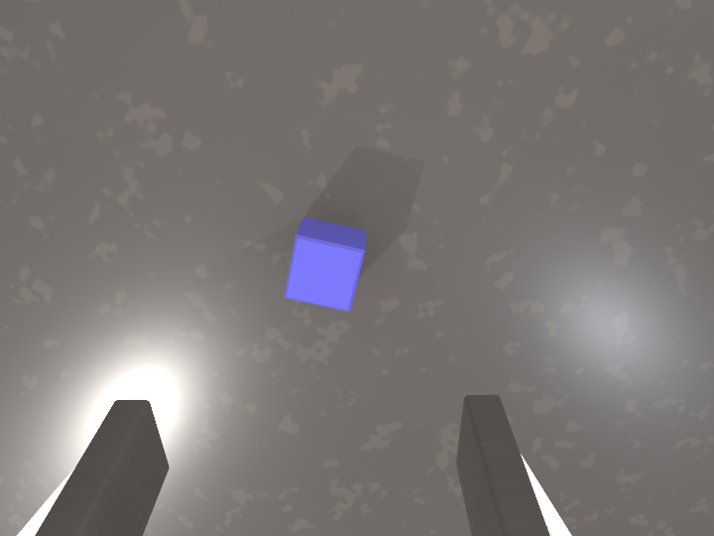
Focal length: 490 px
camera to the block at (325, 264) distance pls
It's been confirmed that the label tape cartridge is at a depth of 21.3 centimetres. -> It's 16.1 centimetres away.
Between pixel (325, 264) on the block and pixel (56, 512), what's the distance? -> It comes to 10.3 centimetres.
